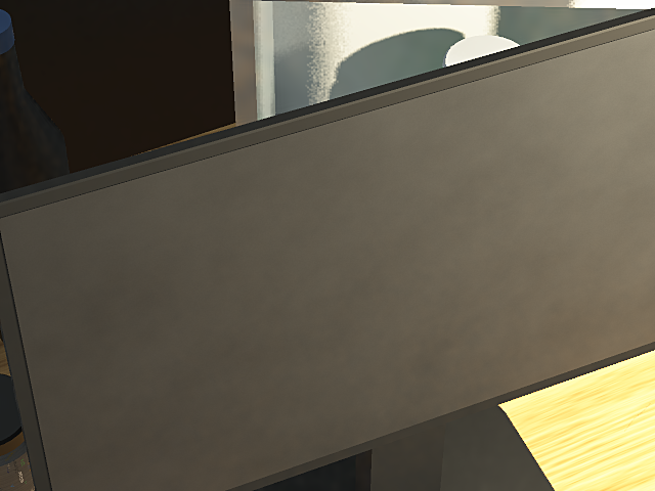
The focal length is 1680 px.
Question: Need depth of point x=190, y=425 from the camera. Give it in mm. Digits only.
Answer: 1011

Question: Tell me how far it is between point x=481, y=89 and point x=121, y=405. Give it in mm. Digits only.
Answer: 275

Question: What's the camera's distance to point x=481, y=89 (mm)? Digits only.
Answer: 911

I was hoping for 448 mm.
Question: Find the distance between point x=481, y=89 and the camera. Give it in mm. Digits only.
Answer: 911

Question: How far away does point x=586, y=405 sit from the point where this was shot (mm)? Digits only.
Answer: 1282

